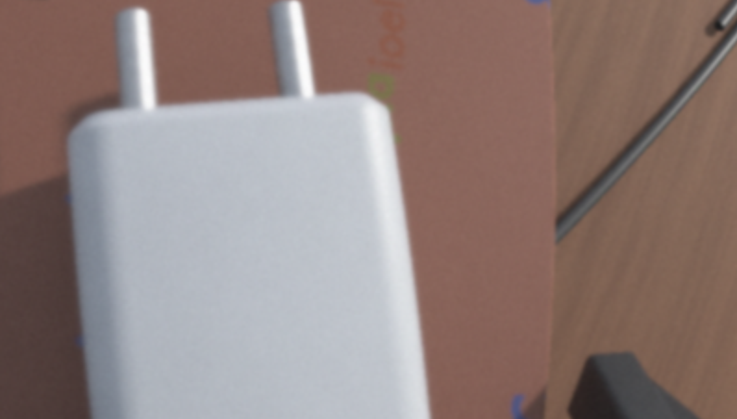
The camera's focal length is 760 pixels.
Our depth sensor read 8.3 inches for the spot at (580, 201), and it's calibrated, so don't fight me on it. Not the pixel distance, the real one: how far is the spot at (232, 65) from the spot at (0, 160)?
1.6 inches
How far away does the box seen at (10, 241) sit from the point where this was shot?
4.1 inches
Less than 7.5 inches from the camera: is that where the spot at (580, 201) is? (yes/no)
No
